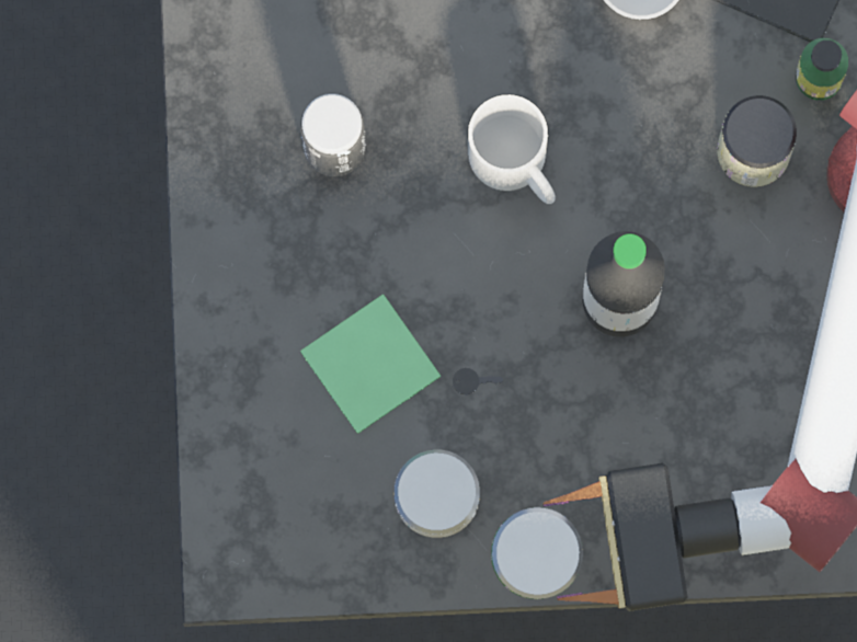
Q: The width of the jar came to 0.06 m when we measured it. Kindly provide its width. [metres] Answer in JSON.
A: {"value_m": 0.06}
